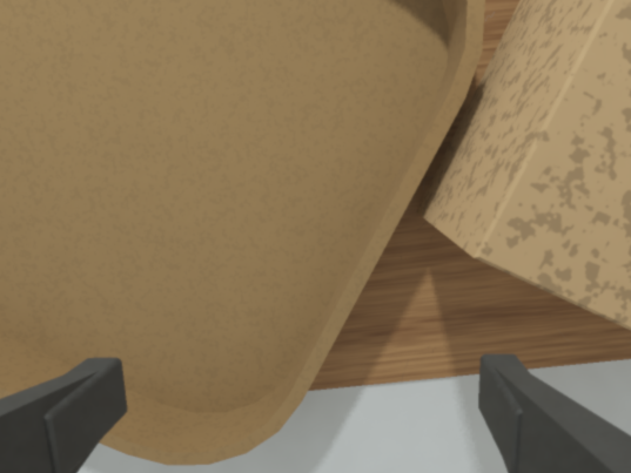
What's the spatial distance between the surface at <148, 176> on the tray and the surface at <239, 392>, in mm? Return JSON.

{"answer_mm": 106}

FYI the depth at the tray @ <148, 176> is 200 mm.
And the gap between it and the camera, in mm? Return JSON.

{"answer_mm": 200}

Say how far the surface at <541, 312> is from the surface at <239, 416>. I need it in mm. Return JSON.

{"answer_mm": 151}

